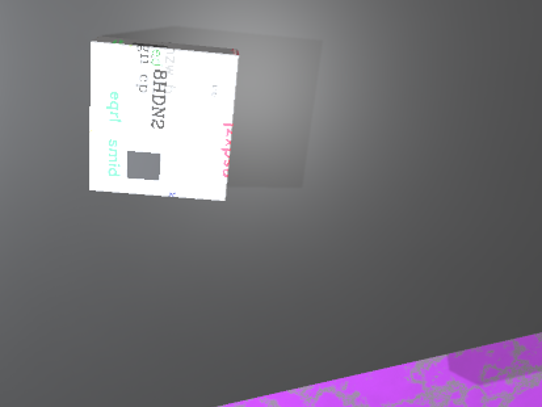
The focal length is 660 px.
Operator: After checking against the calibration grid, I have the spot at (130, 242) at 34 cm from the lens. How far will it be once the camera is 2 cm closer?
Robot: 32 cm
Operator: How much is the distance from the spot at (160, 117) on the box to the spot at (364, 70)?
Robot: ~10 cm
